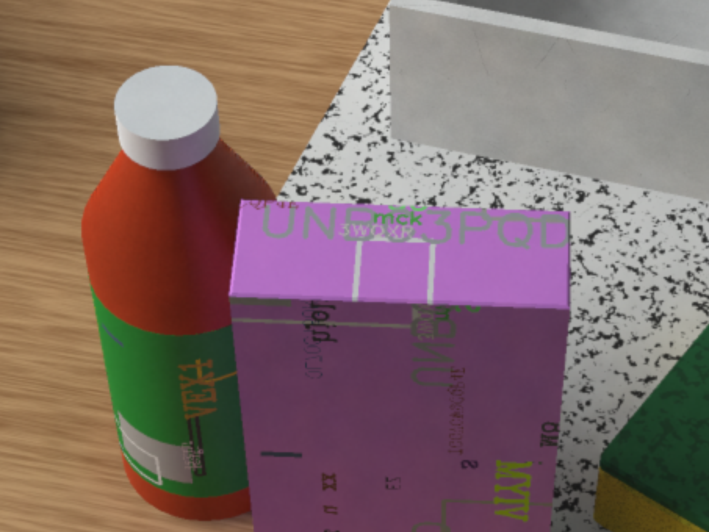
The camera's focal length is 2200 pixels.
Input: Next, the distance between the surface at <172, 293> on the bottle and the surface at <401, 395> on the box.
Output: 3 inches
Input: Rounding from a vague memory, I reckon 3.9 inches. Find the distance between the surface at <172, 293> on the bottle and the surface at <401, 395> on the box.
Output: 3 inches
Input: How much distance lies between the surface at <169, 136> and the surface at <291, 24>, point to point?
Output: 11.5 inches
